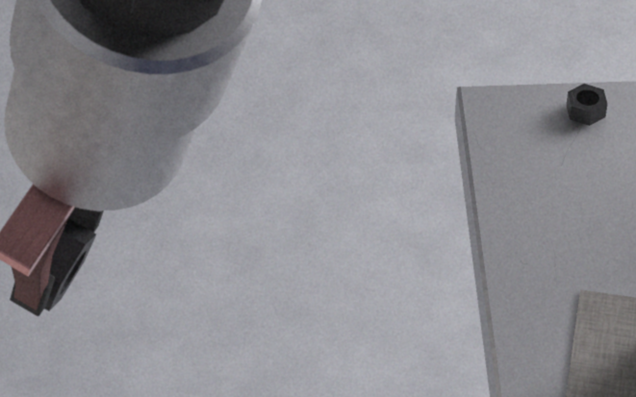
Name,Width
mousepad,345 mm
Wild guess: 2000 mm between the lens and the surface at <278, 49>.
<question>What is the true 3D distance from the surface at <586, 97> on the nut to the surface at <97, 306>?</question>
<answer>I get 1153 mm.</answer>
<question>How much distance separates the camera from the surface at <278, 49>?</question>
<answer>Around 2373 mm.</answer>
